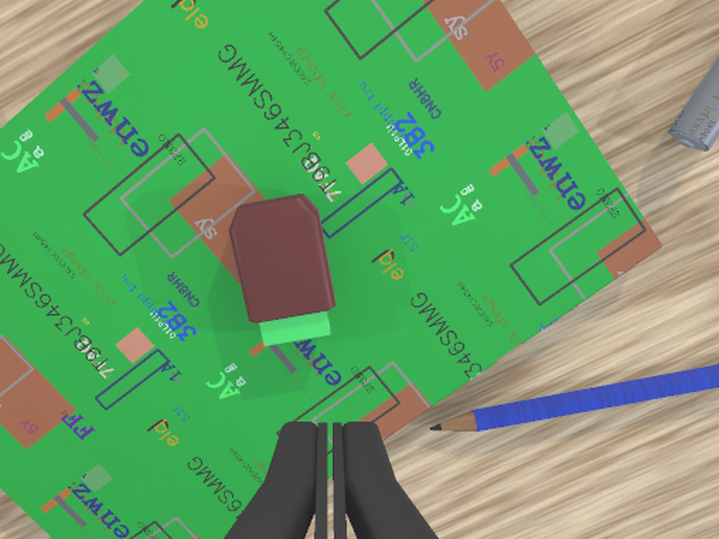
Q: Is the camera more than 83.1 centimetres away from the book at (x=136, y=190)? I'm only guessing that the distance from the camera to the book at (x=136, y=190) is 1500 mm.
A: Nope
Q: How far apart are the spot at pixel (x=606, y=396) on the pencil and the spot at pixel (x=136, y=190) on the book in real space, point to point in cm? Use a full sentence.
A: The distance from the spot at pixel (x=606, y=396) on the pencil to the spot at pixel (x=136, y=190) on the book is 18.5 centimetres.
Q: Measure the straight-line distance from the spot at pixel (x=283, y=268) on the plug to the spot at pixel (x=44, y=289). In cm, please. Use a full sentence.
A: Taking depth into account, the spot at pixel (x=283, y=268) on the plug and the spot at pixel (x=44, y=289) are 8.7 centimetres apart.
